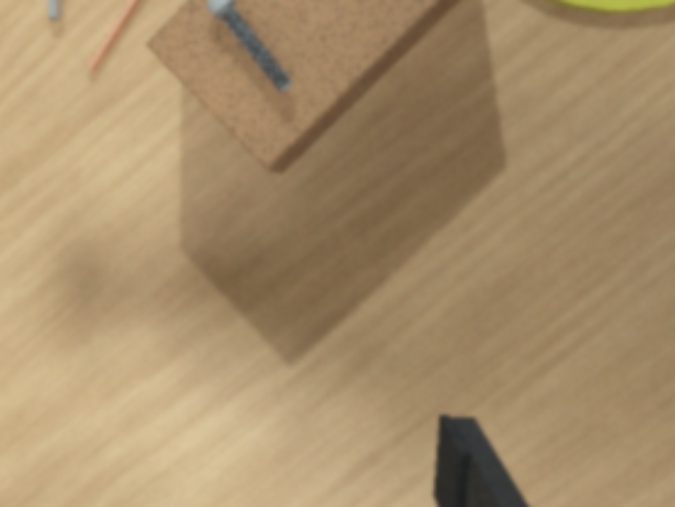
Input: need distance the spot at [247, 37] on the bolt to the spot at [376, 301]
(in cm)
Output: 9.9 cm
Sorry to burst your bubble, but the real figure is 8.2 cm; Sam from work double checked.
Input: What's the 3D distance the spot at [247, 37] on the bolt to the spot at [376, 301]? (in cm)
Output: 8.2 cm
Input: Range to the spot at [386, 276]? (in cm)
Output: 19.6 cm
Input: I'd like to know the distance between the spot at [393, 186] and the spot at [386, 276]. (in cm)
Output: 2.5 cm
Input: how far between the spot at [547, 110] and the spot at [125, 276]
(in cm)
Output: 12.4 cm
